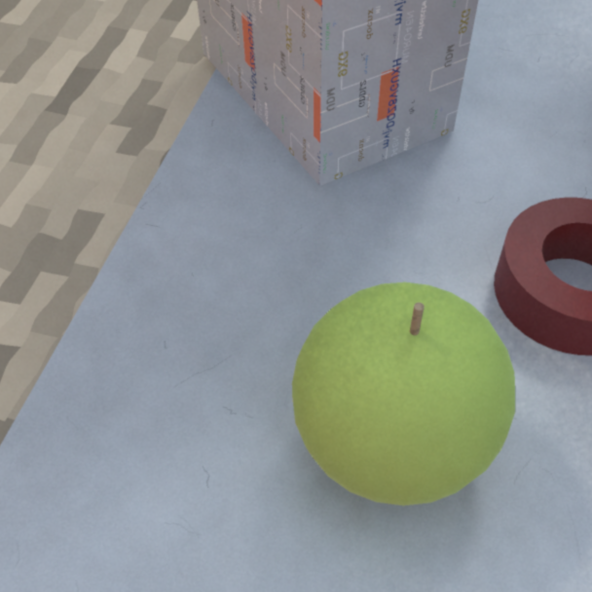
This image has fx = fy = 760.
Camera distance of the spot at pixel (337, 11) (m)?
Around 0.256 m.
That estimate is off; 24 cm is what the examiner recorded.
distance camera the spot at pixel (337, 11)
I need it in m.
From what you told me, 0.24 m.
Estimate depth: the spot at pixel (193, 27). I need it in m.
It's 0.359 m away.
